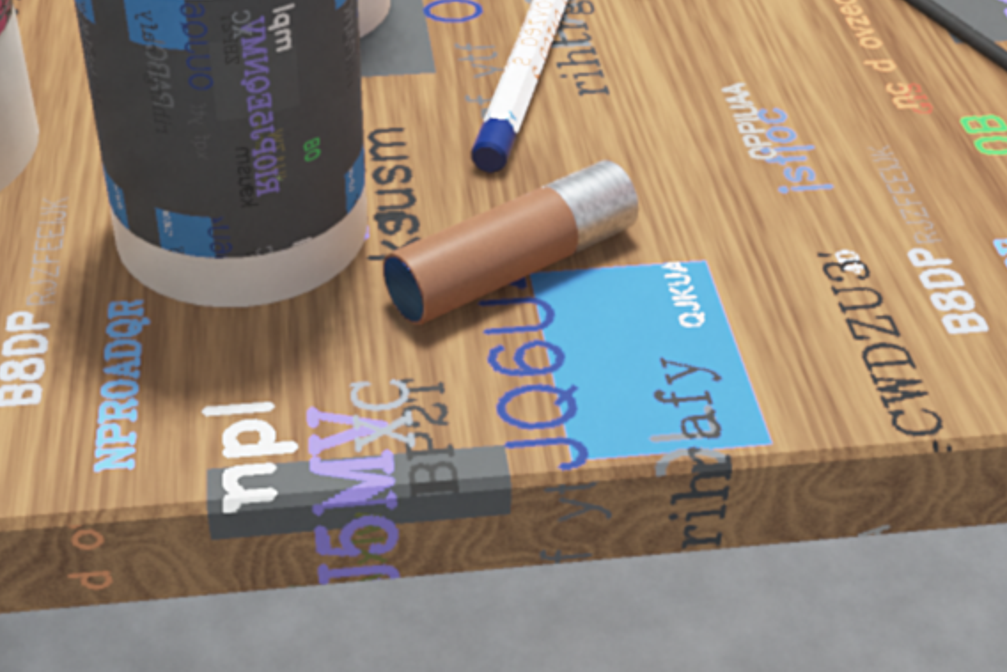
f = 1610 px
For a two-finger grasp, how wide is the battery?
about 1.8 centimetres
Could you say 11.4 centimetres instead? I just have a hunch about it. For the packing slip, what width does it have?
about 1.8 centimetres
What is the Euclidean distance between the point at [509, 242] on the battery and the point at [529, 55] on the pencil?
about 9.4 centimetres
